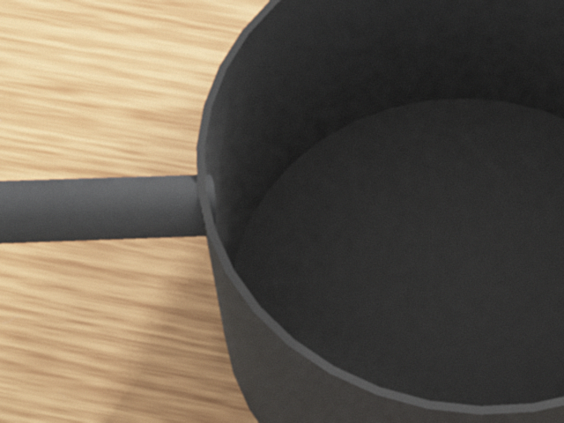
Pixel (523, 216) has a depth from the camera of 86.5 cm.
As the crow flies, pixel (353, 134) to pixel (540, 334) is 11.8 cm.
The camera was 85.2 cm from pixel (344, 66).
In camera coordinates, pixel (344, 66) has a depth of 85.2 cm.
